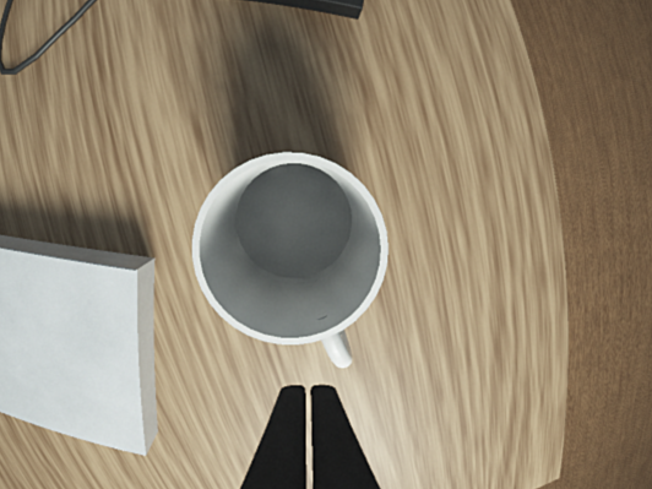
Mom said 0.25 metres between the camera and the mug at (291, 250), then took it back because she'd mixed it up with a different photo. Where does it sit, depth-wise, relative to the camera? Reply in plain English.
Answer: 0.27 metres or so.
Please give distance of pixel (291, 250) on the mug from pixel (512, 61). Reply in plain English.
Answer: They're about 0.214 metres apart.
